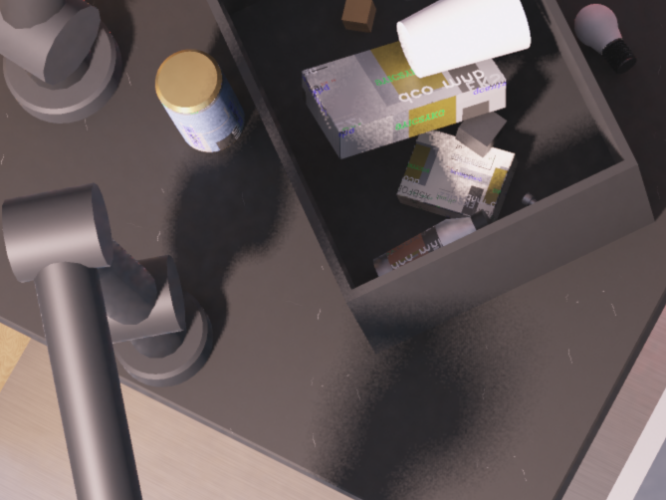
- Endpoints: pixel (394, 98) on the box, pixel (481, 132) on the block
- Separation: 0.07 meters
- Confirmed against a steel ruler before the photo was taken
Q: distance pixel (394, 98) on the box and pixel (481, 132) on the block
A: No need to estimate: it's 0.07 meters.
